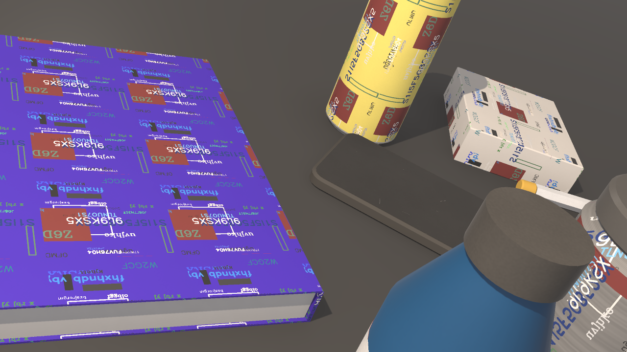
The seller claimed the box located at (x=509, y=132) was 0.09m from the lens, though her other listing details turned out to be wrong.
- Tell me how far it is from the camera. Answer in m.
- About 0.5m.
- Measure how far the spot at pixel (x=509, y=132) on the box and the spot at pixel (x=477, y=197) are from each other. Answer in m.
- About 0.08m.
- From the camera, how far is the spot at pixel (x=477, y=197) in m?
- About 0.45m.
